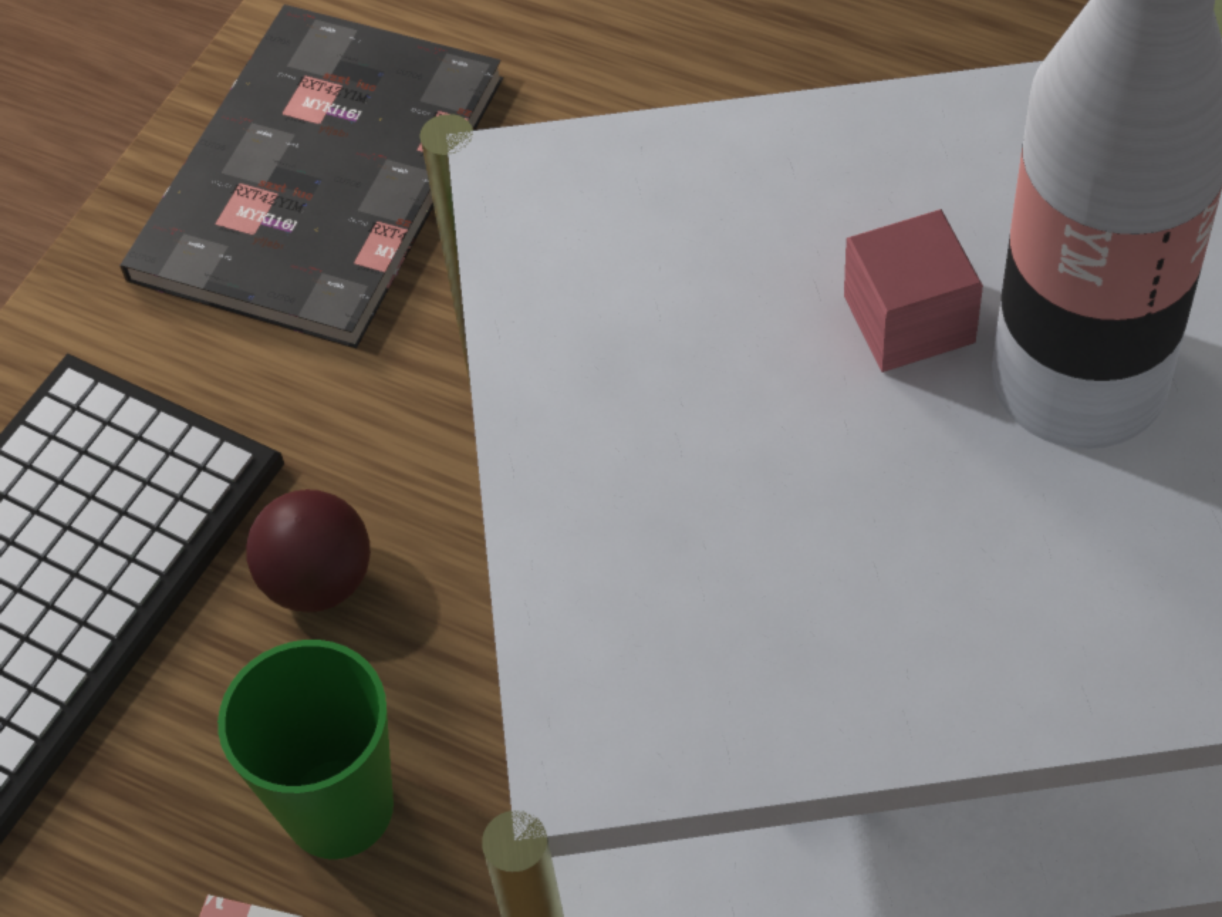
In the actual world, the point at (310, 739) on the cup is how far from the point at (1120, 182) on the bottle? approx. 0.504 m
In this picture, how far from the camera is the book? approx. 1.179 m
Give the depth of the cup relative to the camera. approx. 0.986 m
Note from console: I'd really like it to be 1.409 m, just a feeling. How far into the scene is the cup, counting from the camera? approx. 0.986 m
